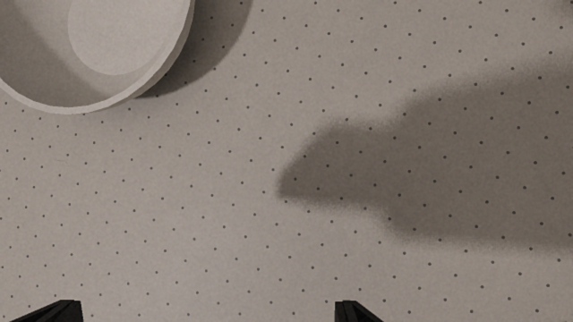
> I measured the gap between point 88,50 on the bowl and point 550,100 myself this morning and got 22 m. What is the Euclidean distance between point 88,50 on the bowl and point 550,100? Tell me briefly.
That 22 m doesn't fit this picture. I'd estimate 22.1 centimeters.
